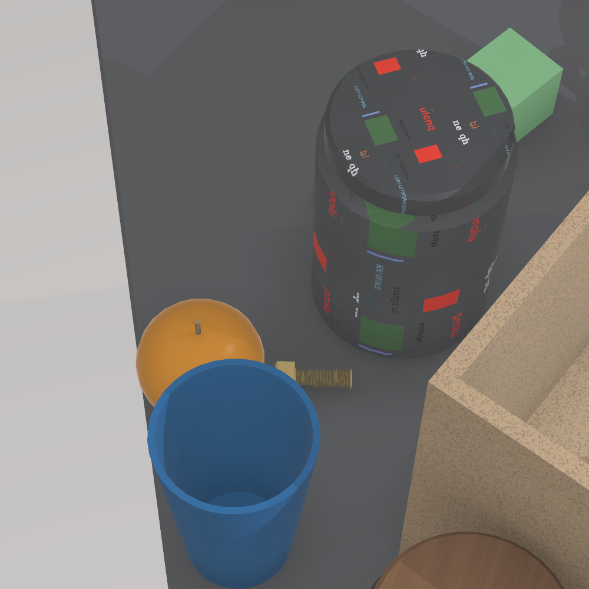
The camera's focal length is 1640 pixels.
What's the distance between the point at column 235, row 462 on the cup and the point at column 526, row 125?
256 millimetres.
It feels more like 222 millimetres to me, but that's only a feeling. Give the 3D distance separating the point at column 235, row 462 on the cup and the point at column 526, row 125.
256 millimetres.
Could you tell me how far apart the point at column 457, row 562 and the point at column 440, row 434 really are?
51 millimetres.
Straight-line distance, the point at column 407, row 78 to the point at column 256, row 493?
203 millimetres.
